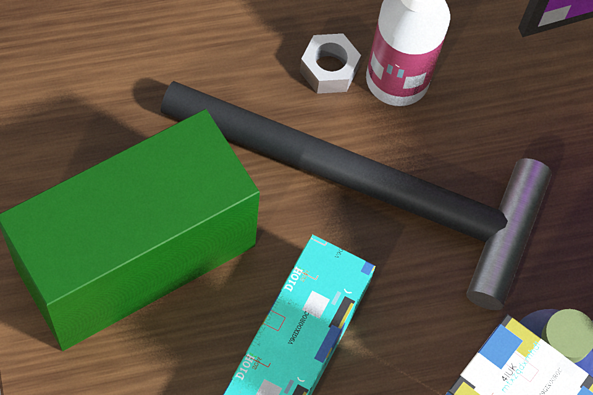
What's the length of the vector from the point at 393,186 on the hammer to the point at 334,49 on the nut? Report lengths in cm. 12.4 centimetres.
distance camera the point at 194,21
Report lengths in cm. 101.1 centimetres.
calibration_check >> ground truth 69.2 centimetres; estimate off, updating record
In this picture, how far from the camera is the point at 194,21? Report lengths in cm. 69.2 centimetres.
